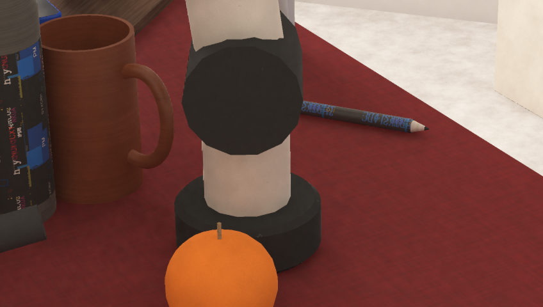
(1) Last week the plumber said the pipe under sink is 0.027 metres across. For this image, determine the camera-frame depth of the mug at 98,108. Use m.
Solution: Close to 1.009 metres.
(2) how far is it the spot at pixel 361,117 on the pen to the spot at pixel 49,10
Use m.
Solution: That's roughly 0.344 metres.
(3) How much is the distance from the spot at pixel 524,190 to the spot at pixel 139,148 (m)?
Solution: It's about 0.273 metres.
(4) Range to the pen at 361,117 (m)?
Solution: It's 1.141 metres away.
